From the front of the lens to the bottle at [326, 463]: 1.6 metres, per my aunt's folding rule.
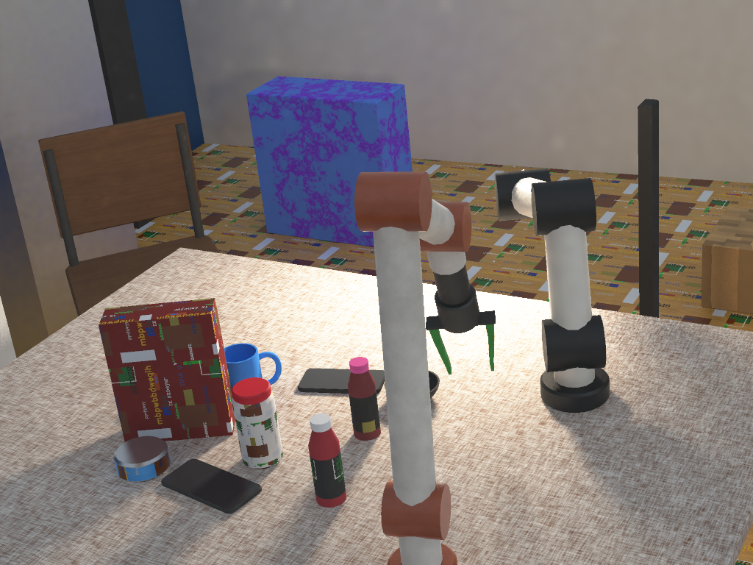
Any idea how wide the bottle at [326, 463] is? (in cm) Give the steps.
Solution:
Depth = 160.0 cm (from the question)
Endpoints: (310, 462), (341, 458)
Apparent size = sqrt((341 - 310)^2 + (462 - 458)^2) = 31 px
Focal length: about 1230 px
Physical size = depth * apparent size / focal length = 160.0 * 31 / 1230 = 4.0 cm
